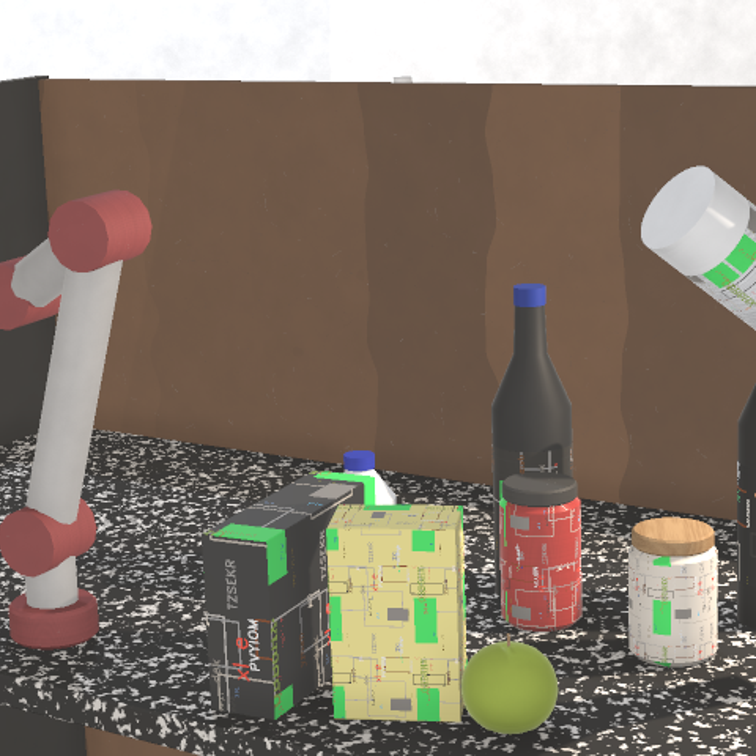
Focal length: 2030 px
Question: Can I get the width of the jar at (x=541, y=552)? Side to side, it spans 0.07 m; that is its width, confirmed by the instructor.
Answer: 0.07 m wide.

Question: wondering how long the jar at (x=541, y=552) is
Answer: 0.14 m end to end.

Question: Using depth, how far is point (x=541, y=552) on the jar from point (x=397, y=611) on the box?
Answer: It comes to 0.23 m.

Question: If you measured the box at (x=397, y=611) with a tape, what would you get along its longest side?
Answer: 0.17 m end to end.

